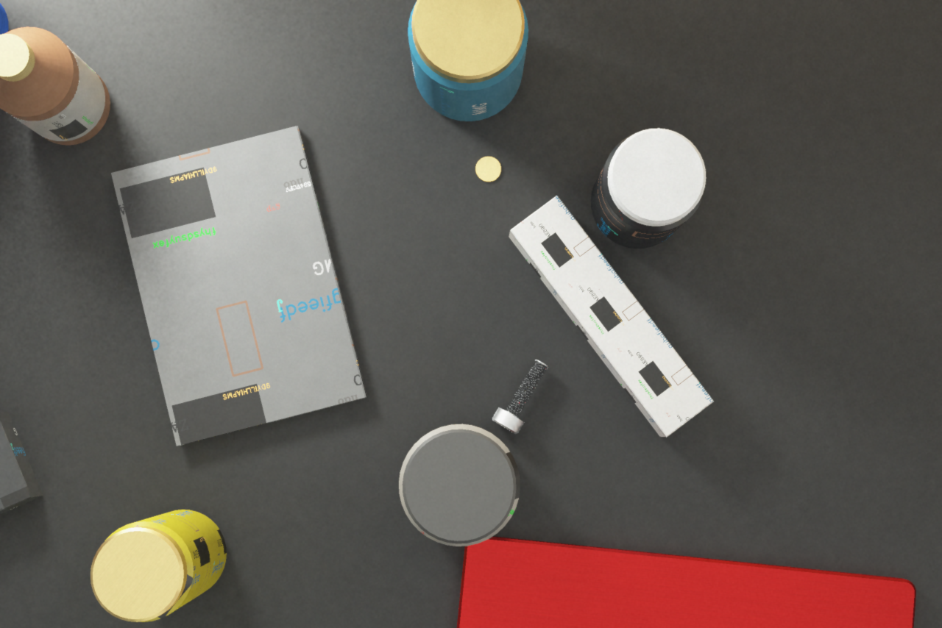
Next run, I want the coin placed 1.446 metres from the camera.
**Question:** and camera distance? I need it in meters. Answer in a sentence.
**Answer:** Seen from the camera, the coin lies at a depth of 1.055 metres.

